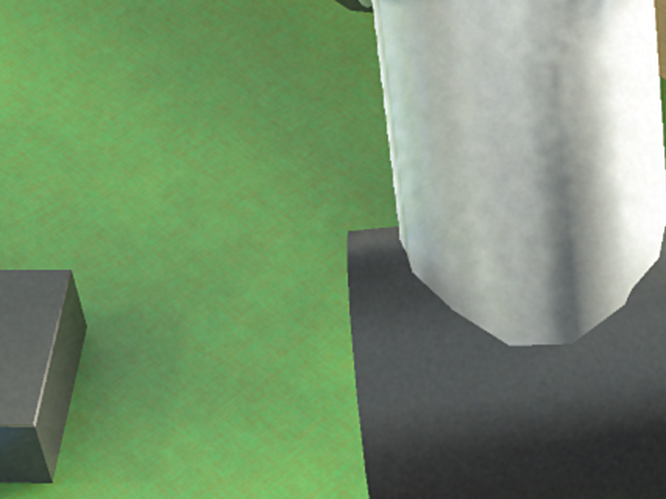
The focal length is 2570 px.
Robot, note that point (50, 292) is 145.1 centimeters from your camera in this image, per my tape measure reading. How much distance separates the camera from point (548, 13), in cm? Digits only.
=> 96.3
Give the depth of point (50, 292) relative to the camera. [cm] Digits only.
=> 145.1
